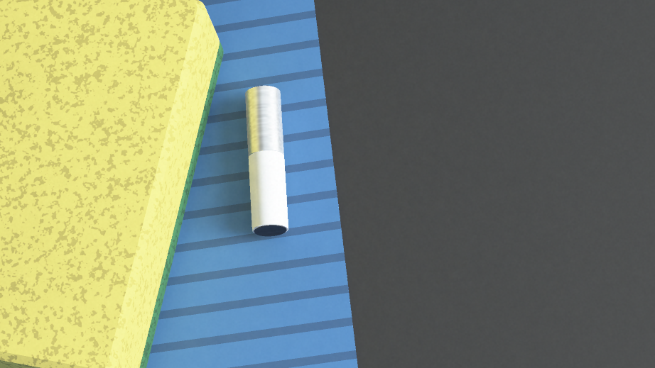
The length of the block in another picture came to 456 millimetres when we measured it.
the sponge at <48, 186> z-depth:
507 millimetres
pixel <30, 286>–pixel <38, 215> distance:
21 millimetres
